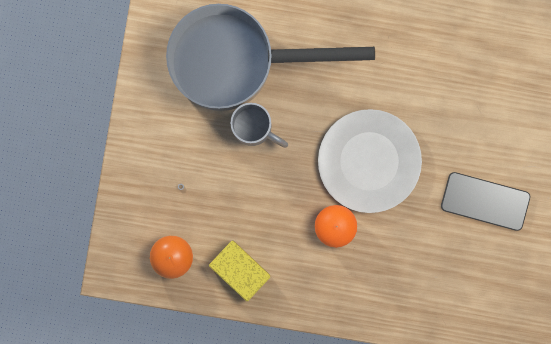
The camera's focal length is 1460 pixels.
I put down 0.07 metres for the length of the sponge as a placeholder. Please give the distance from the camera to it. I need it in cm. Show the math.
Real span ≈ 8.7 cm
Edges: (220, 252), (259, 289)
Apparent span = √((259 − 220)² + (289 − 252)²) = 54 px
Depth = focal length × real span ÷ apparent span = 1460 × 8.7 ÷ 54 = 235.2 cm
